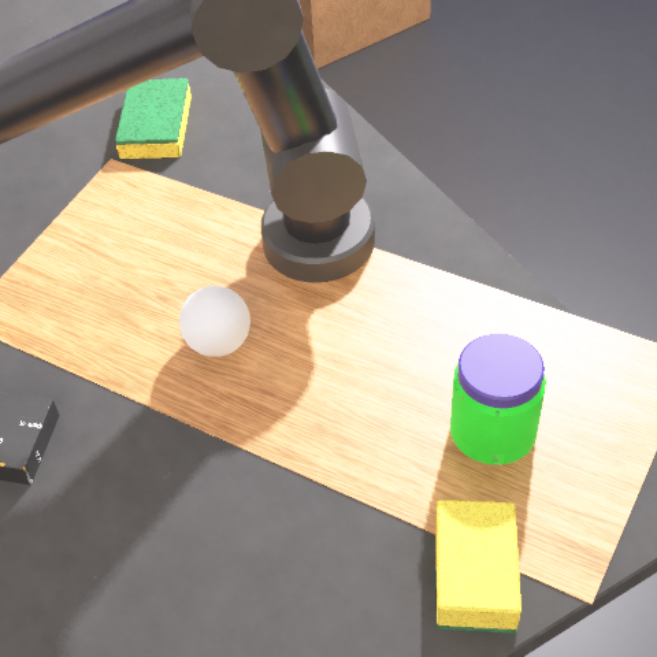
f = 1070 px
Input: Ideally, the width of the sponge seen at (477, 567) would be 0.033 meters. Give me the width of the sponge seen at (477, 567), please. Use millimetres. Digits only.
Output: 60
